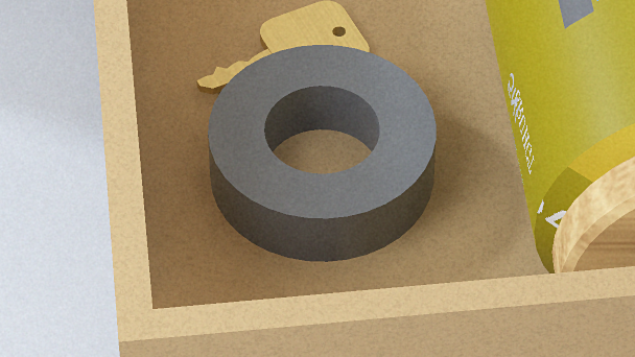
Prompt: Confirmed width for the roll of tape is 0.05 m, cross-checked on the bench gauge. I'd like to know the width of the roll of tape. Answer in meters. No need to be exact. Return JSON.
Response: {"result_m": 0.05}

